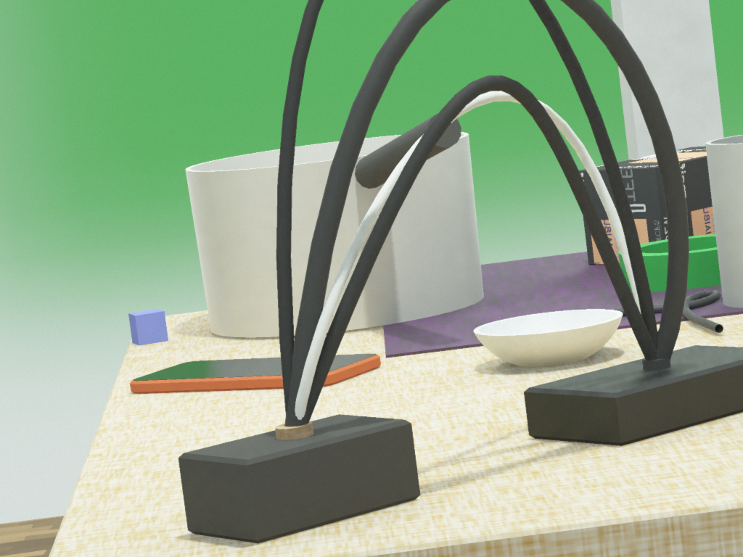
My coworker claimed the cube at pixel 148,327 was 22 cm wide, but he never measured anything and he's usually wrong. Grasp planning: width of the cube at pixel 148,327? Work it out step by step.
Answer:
Distance from the camera ≈ 193.4 cm
Edge pixels: (131, 329), (165, 324)
Span in pixels = √((165 − 131)² + (329 − 324)²) = 34 px
Focal length ≈ 2770 px
Actual span = distance from the camera × span in pixels / focal length = 193.4 × 34 / 2770 = 2.4 cm
